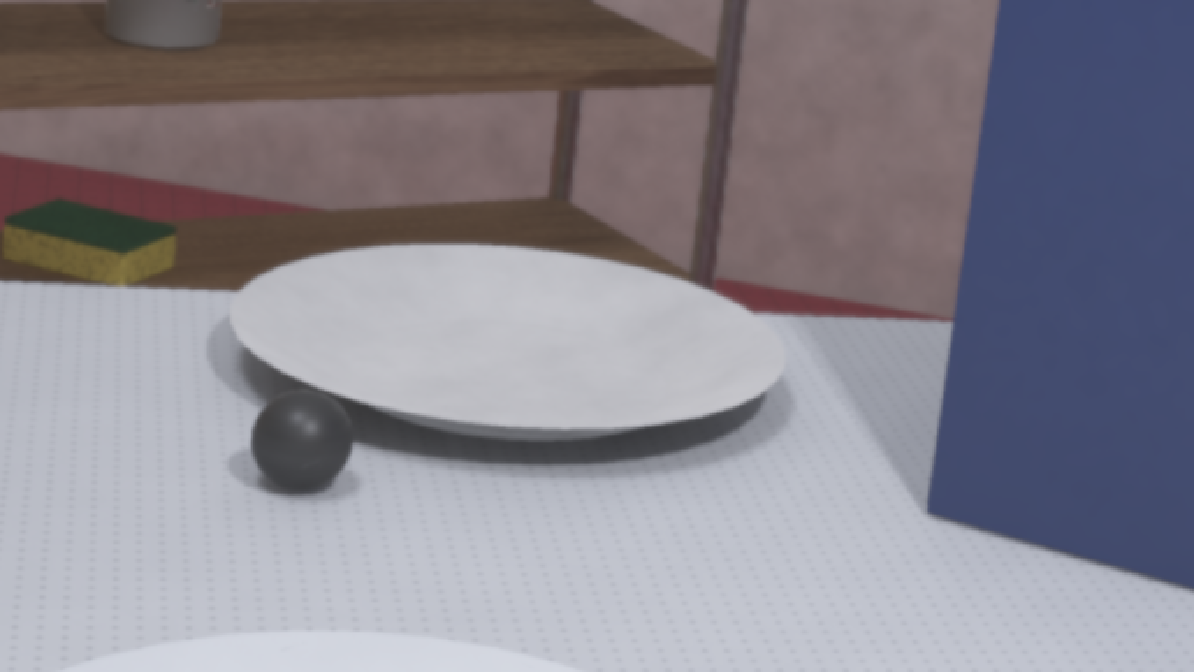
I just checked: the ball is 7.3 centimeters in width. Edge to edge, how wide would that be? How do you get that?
Real size = 7.3 cm, as given
So the width is 7.3 cm.
